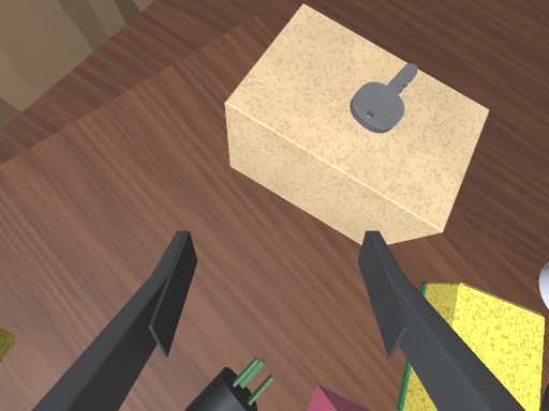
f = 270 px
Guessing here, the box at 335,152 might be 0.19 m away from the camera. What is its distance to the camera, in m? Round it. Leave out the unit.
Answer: 0.13
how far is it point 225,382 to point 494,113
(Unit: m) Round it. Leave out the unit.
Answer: 0.32
